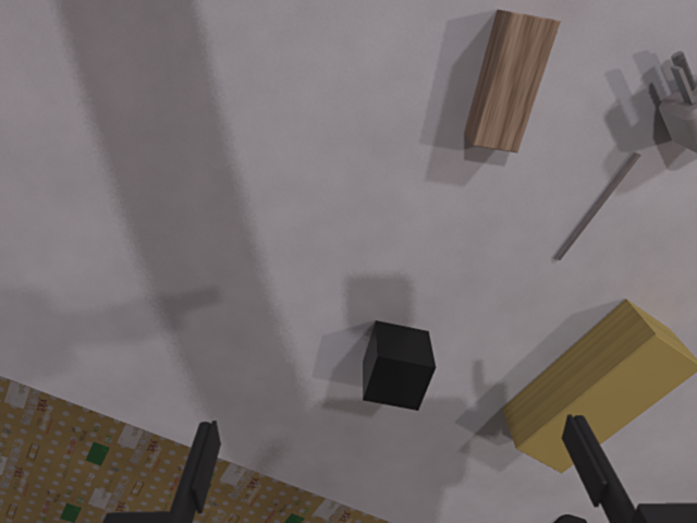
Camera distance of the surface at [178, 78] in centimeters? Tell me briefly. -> Looks like 23.2 cm.
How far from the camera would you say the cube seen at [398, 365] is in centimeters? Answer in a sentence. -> It's roughly 26.9 cm from the lens.
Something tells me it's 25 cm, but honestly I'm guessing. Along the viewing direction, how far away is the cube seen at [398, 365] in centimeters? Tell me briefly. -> About 26.9 cm from the camera.
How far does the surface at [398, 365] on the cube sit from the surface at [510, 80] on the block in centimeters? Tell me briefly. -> Somewhere around 14.9 cm.
